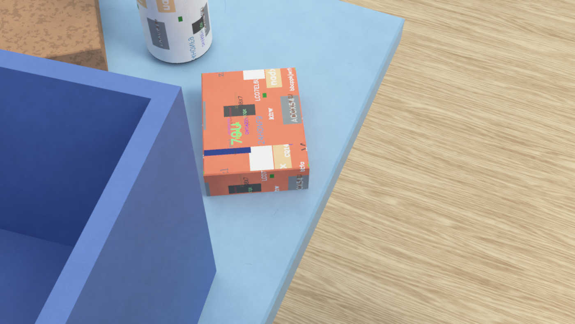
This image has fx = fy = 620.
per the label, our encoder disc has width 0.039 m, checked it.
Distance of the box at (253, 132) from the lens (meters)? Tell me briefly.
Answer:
Roughly 0.424 m from the viewpoint.
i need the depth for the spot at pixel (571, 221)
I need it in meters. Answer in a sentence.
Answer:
It's 1.289 m away.
